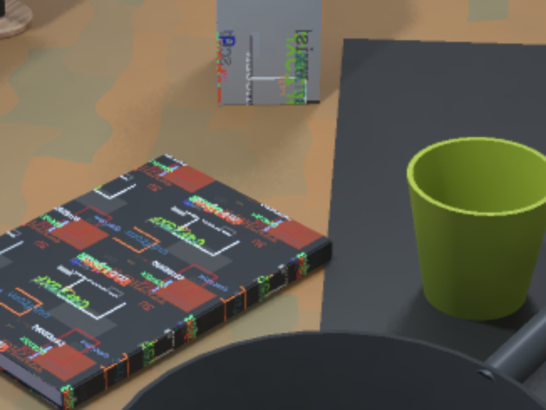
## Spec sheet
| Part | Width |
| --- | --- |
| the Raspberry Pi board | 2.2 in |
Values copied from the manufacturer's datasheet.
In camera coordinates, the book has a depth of 46.7 in.
